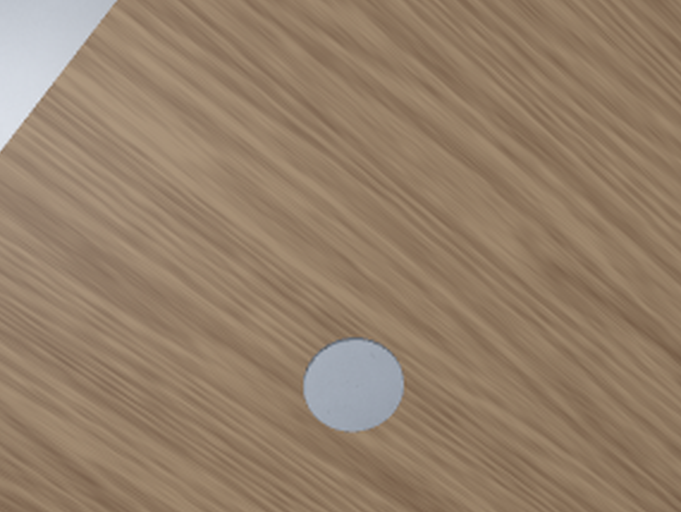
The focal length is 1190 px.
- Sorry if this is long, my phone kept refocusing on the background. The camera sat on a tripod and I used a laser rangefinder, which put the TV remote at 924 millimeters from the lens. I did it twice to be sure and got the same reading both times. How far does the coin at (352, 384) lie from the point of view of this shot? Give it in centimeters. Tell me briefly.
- 29.4 cm from the camera.
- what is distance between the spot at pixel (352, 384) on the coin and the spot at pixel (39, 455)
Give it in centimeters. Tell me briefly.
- About 8.1 cm apart.
